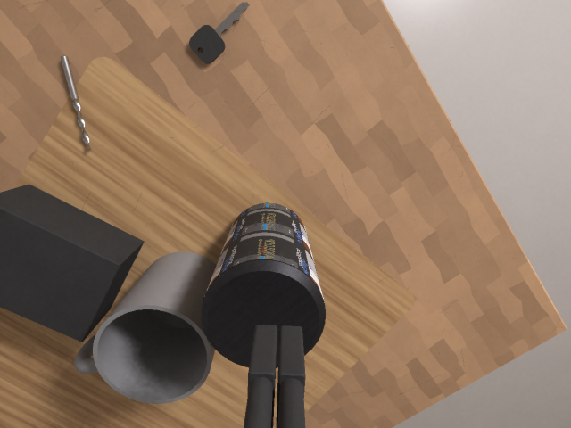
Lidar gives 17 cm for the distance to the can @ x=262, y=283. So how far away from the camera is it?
17 cm
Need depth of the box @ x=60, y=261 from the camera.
24.1 cm
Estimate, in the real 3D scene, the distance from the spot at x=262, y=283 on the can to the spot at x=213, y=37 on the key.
18 cm
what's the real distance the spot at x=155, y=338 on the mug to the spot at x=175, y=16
24.7 cm
